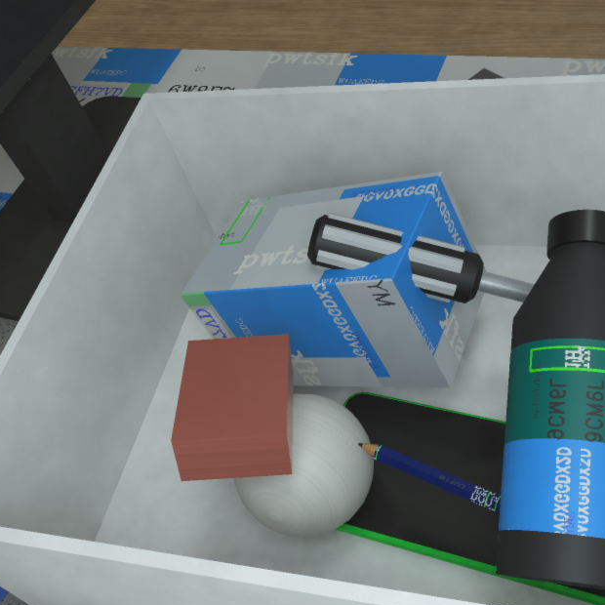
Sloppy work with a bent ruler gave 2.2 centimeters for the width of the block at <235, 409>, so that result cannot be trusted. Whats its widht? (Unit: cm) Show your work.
Distance ≈ 33.5 cm
Opposite edges: (176, 411), (292, 404)
Size in pixels = √((292 - 176)² + (411 - 404)²) = 116 px
Focal length ≈ 820 px
Actual size = distance · size in pixels / focal length = 33.5 · 116 / 820 = 4.7 cm
